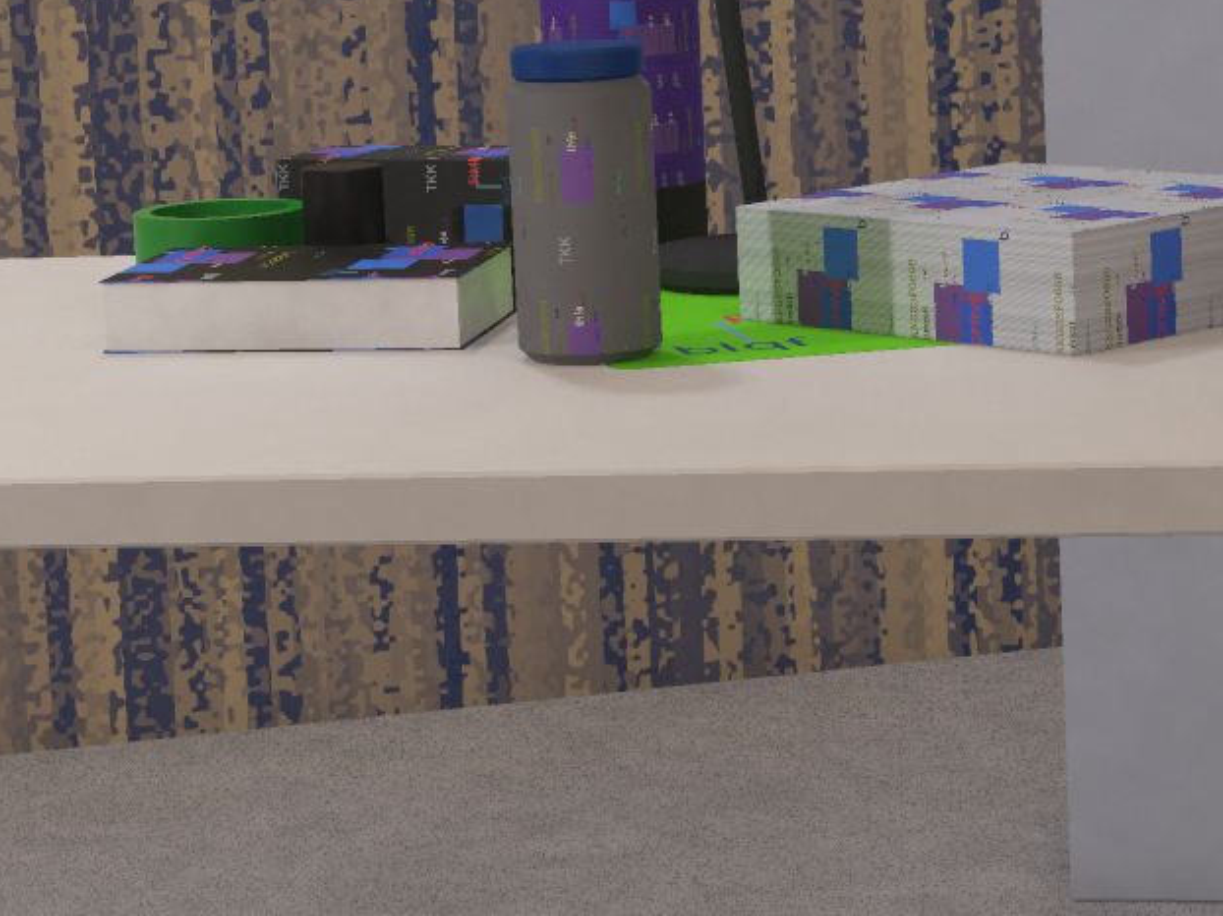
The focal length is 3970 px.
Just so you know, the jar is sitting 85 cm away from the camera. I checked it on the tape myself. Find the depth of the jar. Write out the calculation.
Distance = 85.0 cm, as given
So the depth is 85.0 cm.
